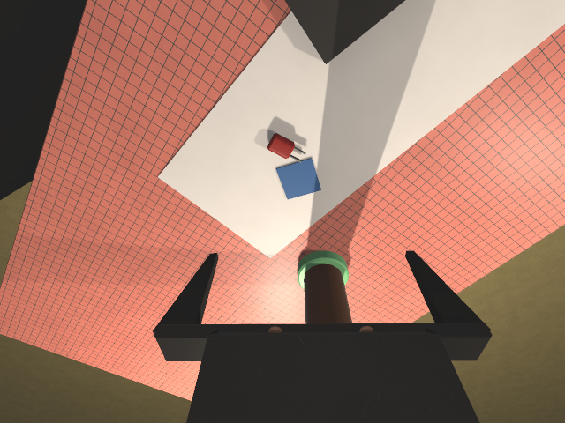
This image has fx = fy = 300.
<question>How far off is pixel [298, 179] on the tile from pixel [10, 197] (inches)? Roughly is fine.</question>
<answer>56 inches</answer>
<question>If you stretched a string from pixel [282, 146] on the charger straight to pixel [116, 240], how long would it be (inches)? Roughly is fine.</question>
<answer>13 inches</answer>
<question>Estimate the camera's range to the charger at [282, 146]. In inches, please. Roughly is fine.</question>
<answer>16 inches</answer>
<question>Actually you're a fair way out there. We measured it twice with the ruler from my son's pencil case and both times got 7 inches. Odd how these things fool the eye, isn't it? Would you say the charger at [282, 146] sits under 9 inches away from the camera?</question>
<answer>yes</answer>
